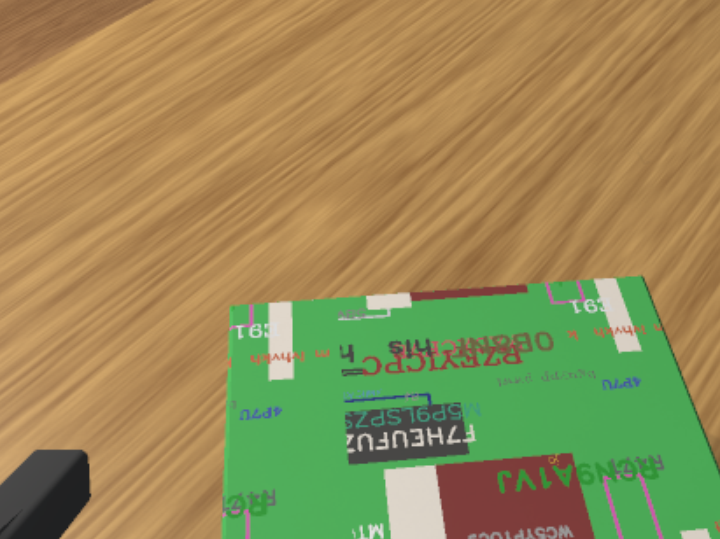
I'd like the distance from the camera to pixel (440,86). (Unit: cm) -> approximately 33 centimetres
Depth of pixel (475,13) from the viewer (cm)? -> approximately 36.4 centimetres
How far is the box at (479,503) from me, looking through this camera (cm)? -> approximately 17.1 centimetres
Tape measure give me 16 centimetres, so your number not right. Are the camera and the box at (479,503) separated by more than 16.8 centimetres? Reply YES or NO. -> NO
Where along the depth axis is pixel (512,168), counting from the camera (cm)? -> approximately 28 centimetres
